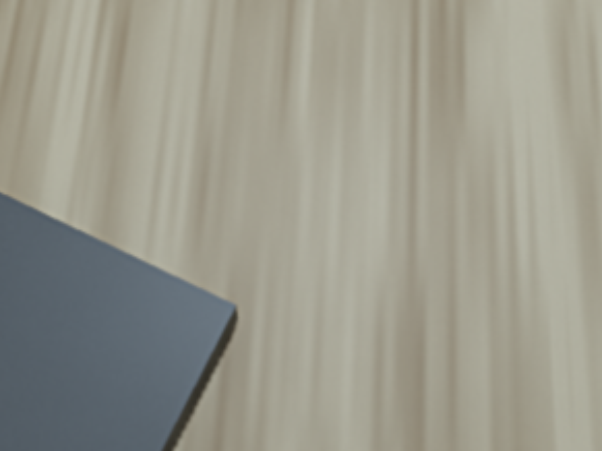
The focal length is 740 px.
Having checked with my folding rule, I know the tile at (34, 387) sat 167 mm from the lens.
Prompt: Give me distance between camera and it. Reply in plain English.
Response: It's 167 mm away.

